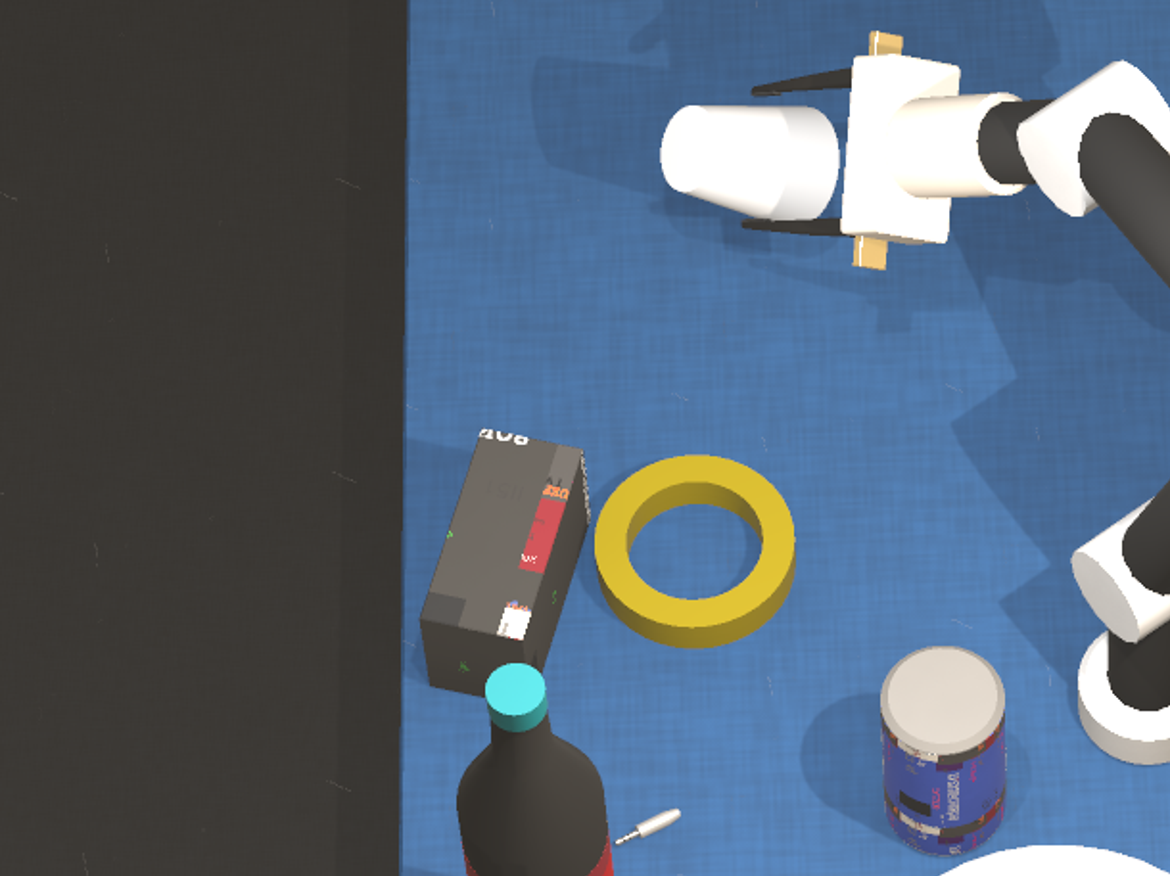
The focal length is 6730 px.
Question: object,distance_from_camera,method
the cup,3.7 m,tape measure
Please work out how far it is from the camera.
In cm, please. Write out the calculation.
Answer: Depth ≈ 370.0 cm (as stated)
There's nothing to calculate: the depth is 370.0 cm.
